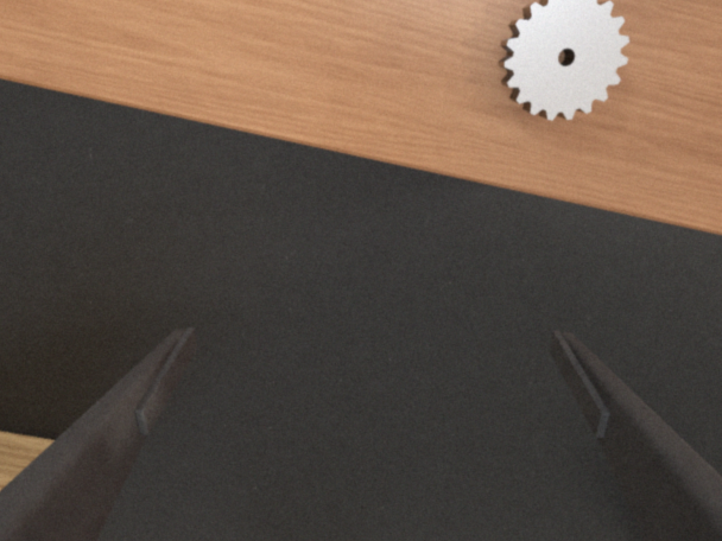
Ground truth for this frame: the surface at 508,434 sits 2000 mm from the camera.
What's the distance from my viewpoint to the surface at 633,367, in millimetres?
1857 mm
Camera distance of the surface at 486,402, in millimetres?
1942 mm
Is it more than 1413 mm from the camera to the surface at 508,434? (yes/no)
Yes
